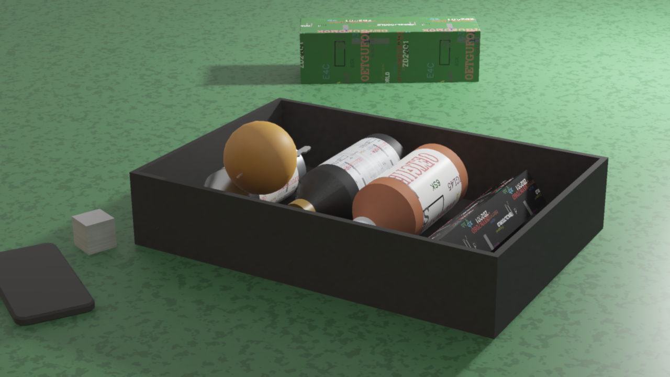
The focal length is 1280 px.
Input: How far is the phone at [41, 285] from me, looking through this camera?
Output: Looks like 114.2 cm.
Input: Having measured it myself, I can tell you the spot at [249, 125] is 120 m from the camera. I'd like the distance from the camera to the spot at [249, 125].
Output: 120 m can't be right. It looks like about 120.7 cm.
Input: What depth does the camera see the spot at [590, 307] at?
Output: Its depth is about 111.1 cm.
